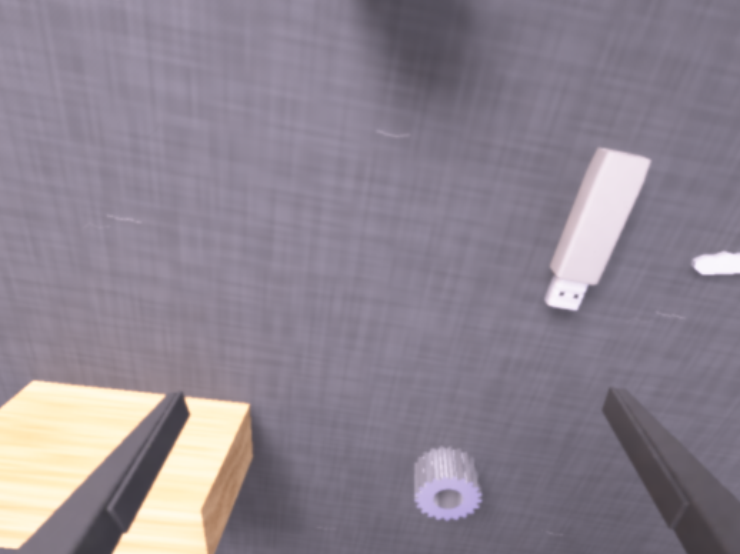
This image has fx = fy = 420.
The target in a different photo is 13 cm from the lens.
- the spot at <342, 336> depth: 15 cm
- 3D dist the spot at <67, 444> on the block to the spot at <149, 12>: 13 cm
